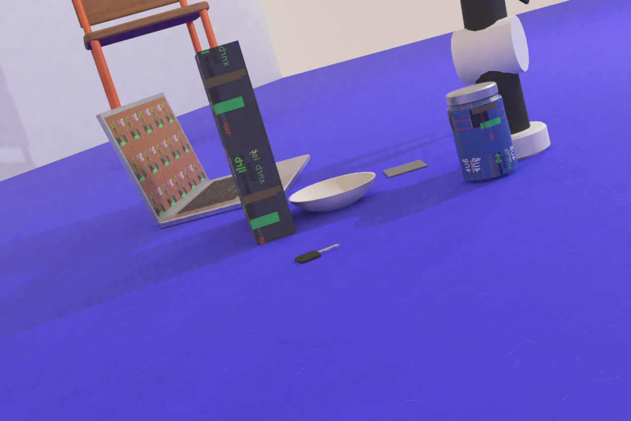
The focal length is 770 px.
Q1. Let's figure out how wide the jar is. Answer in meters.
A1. 0.071 meters.

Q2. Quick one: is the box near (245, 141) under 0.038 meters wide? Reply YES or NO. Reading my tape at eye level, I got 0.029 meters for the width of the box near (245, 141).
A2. YES.

